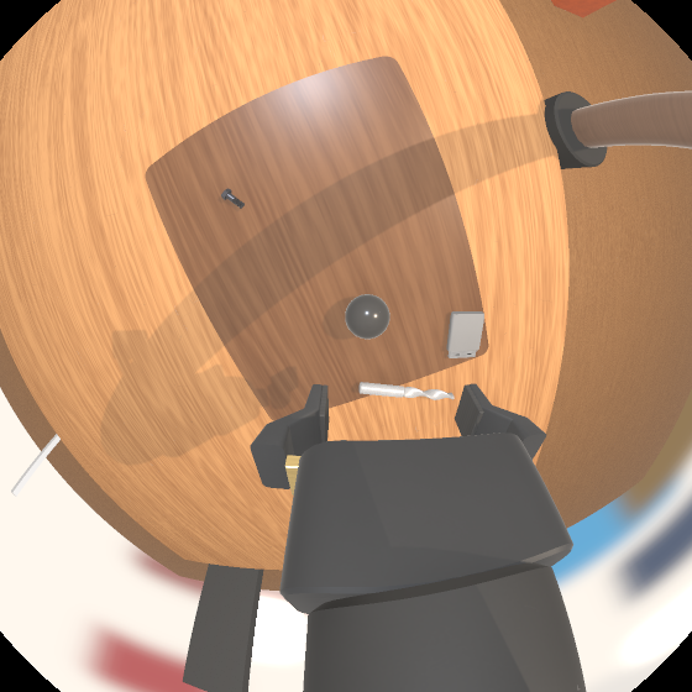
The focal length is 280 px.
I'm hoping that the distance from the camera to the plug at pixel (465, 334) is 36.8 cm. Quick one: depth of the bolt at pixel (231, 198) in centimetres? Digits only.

20.7

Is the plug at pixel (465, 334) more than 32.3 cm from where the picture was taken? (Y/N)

N

